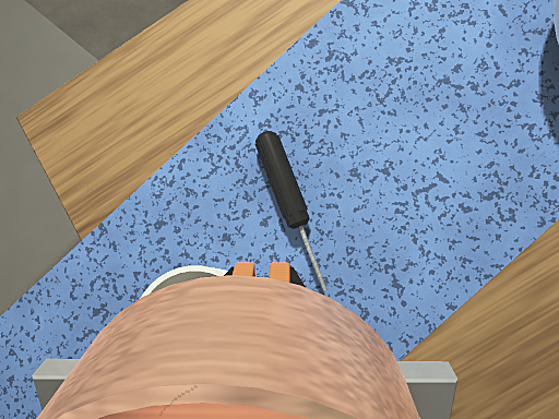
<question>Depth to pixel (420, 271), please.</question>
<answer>about 28.8 cm</answer>
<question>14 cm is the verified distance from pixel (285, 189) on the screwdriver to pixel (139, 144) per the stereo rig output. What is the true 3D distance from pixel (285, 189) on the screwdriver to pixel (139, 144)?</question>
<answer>14 cm</answer>
